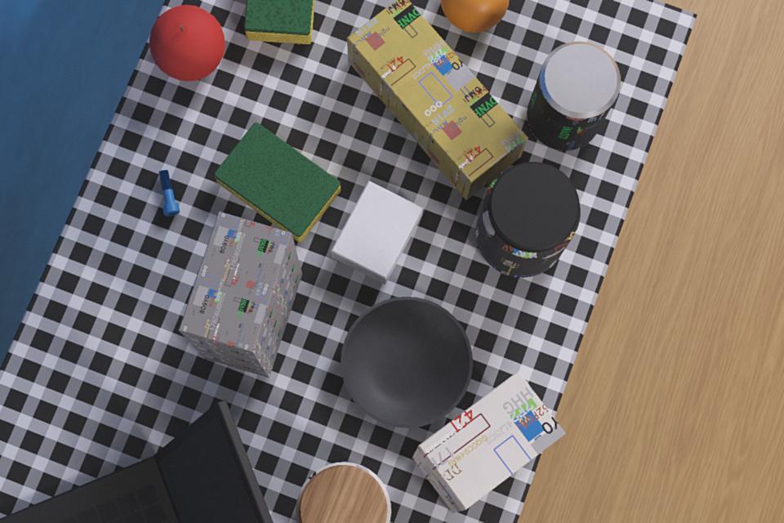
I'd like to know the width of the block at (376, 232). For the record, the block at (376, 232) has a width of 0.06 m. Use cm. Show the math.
Actual span ≈ 6.0 cm (your figure)
There's nothing to calculate: the width is 6.0 cm.
